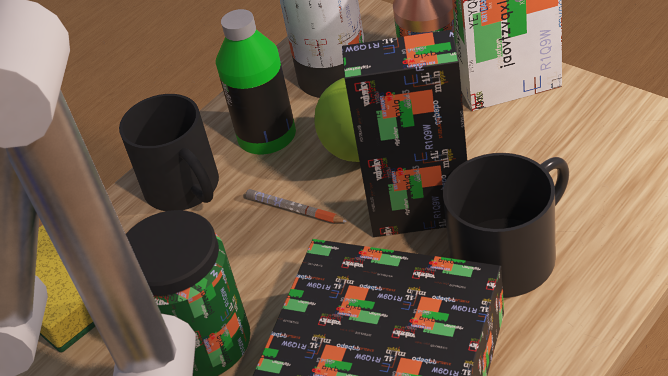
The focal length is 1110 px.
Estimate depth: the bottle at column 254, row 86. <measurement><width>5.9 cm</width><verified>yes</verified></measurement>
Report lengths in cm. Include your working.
Real span = 5.9 cm, as given
Edges: (222, 89), (283, 73)
Span in the image = sqrt((283 - 222)^2 + (89 - 73)^2) = 63 px
Distance = focal length * real span / span in the image = 1110 * 5.9 / 63 = 104.0 cm
